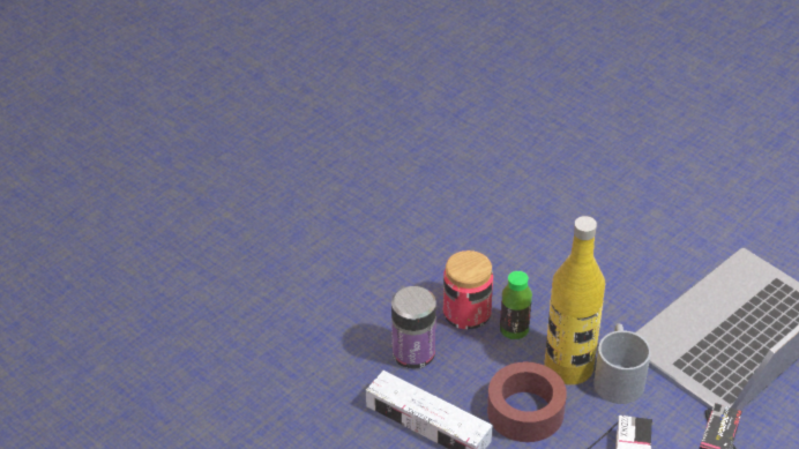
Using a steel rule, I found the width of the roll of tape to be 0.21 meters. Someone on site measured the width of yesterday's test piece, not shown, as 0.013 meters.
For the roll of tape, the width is 0.21 meters.
